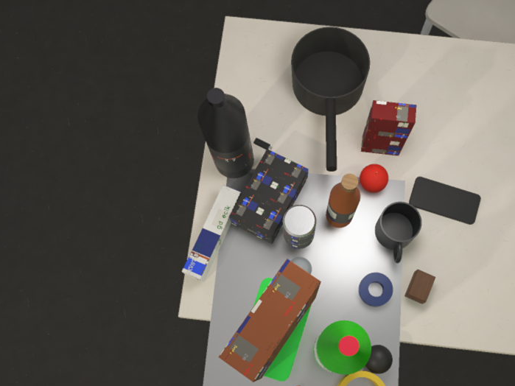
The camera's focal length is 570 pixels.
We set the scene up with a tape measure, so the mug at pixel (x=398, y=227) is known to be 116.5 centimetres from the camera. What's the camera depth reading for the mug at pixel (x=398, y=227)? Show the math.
Depth ≈ 116.5 cm (your figure)
So the depth is 116.5 cm.
